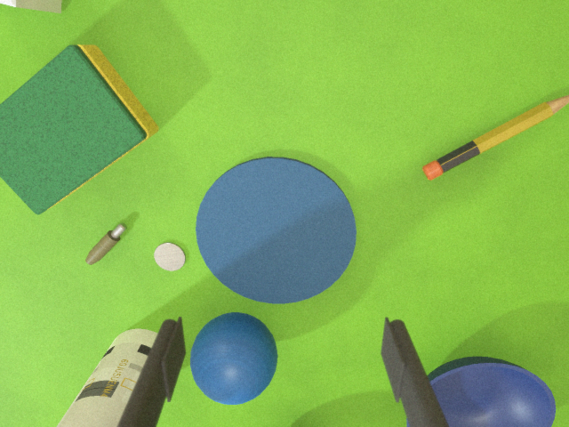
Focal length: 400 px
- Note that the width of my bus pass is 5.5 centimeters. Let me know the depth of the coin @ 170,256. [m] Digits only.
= 0.264
